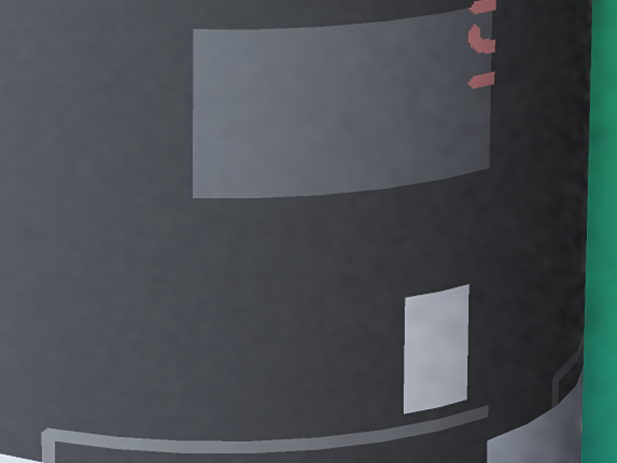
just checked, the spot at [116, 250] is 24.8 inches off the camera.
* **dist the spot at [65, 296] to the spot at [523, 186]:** 2.5 inches
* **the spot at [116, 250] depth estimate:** 24.8 inches
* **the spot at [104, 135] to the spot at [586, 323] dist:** 5.9 inches
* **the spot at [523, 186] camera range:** 25.5 inches
